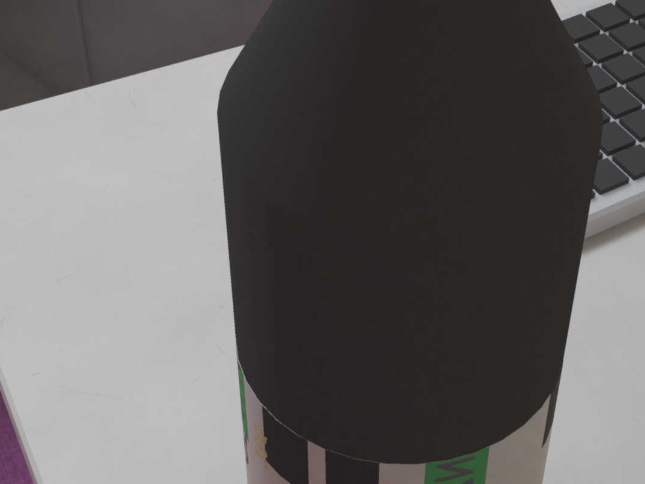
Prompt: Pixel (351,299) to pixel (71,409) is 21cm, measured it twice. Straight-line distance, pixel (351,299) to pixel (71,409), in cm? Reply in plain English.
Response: It's 21cm, as stated.

